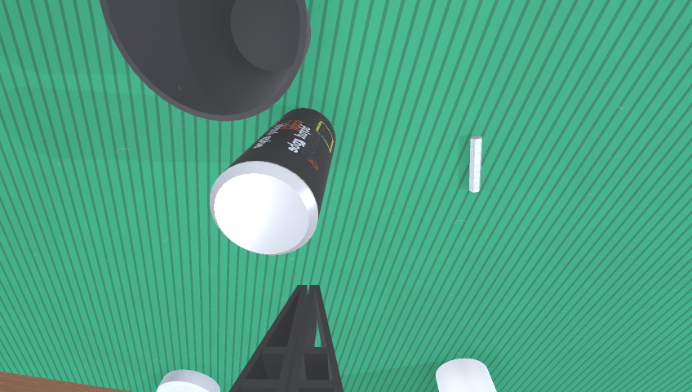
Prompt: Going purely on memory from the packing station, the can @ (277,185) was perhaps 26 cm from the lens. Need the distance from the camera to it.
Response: 12.6 cm

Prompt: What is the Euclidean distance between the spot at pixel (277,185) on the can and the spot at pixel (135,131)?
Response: 21.3 cm

